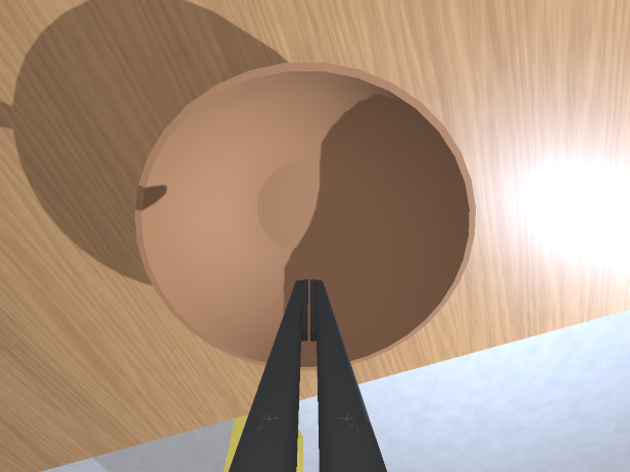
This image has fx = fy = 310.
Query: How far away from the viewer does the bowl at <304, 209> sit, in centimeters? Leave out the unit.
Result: 20.9
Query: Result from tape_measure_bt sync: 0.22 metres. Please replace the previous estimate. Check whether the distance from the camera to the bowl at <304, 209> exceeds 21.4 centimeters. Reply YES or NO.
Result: YES
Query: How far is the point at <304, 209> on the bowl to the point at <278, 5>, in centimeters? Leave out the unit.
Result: 11.9
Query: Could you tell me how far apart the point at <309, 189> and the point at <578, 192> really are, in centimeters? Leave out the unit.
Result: 19.4
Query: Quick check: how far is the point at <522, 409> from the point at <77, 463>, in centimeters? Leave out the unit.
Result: 206.9
